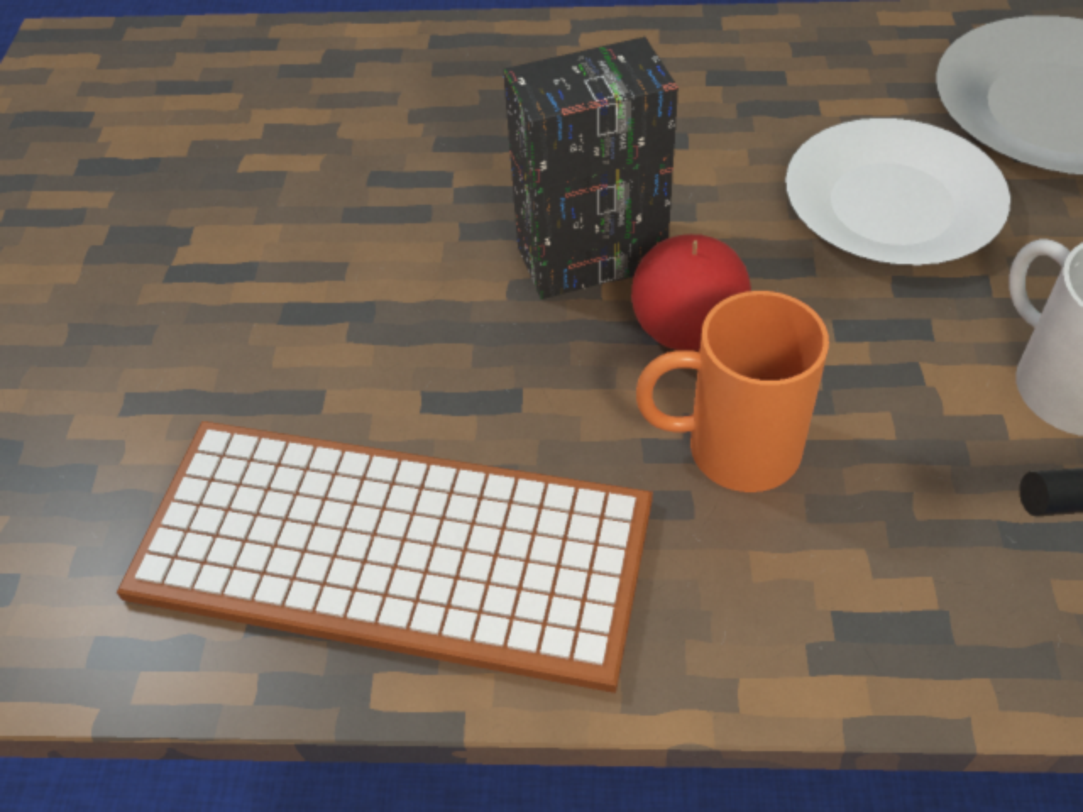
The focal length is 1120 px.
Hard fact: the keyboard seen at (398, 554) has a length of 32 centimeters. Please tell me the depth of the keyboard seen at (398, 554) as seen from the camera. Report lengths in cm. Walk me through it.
True size = 32.0 cm (your figure)
Edge pixels: (161, 503), (633, 592)
Size in pixels = √((633 − 161)² + (592 − 503)²) = 480 px
Depth = focal length × true size / size in pixels = 1120 × 32.0 / 480 = 74.7 cm
